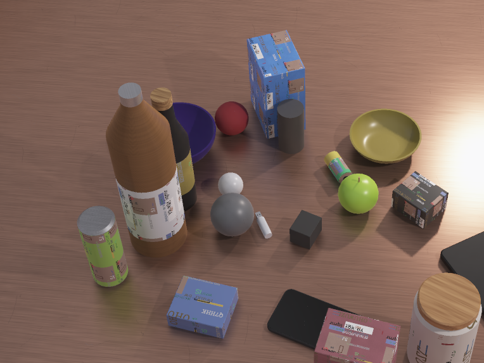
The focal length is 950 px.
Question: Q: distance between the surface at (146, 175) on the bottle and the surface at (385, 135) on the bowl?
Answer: about 46 cm

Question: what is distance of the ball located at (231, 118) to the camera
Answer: about 156 cm

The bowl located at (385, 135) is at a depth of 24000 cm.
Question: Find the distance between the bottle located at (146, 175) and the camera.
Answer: about 130 cm

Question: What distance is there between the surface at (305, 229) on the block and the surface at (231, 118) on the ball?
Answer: about 25 cm

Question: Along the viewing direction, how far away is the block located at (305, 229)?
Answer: about 143 cm

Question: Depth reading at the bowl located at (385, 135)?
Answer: I think there's been a mix-up: it looks like 159 cm, not 24000 cm.

